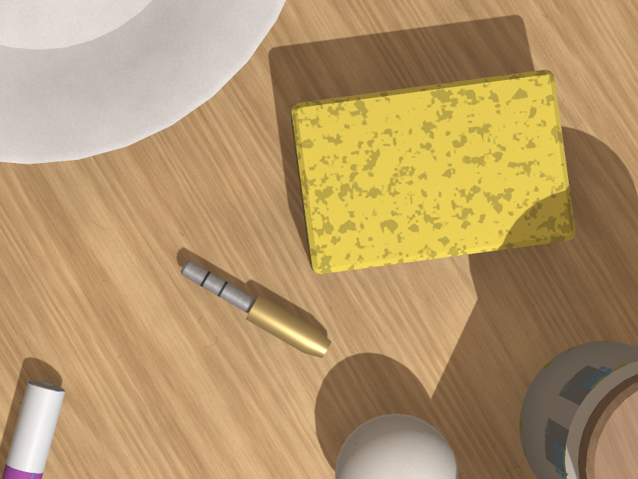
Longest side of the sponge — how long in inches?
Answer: 3.7 inches
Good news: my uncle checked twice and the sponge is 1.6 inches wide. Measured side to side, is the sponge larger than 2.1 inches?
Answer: No
